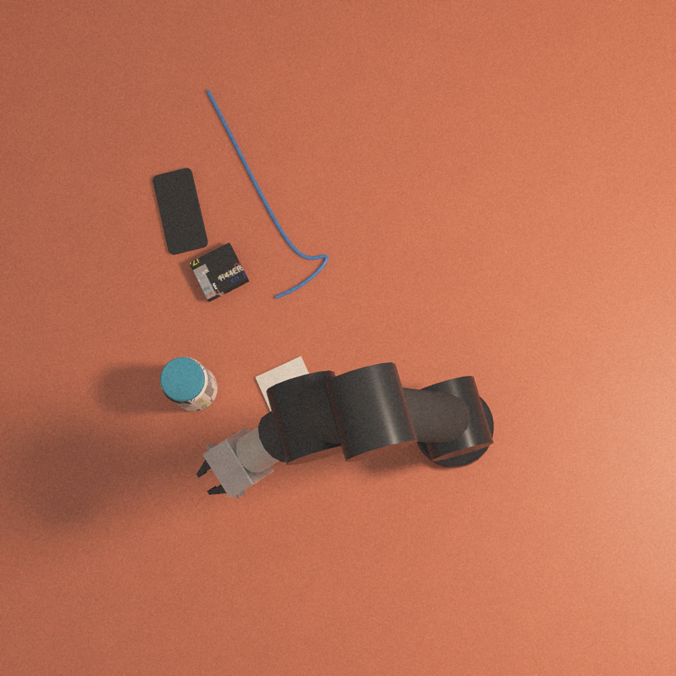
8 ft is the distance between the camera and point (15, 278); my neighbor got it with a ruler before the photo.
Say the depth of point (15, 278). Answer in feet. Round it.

8

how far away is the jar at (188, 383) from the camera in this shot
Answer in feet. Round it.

7

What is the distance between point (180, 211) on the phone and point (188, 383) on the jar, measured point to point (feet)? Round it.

1

